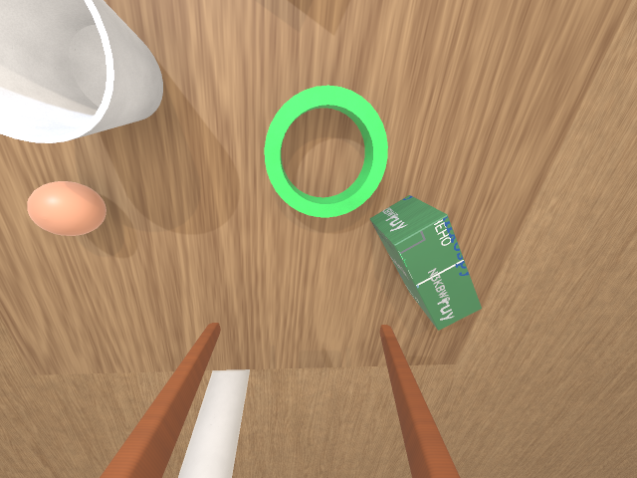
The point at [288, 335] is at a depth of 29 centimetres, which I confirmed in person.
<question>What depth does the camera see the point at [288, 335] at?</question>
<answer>29 centimetres</answer>
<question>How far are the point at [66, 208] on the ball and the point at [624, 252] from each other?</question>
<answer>197.3 centimetres</answer>
